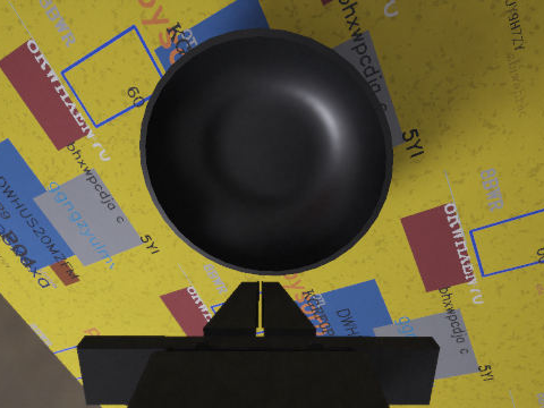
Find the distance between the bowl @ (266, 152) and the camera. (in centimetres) 18.4cm
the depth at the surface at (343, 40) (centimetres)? 16cm
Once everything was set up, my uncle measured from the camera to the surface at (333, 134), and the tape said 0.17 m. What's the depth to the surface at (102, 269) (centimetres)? 23.6cm
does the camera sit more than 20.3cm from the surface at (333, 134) Nope
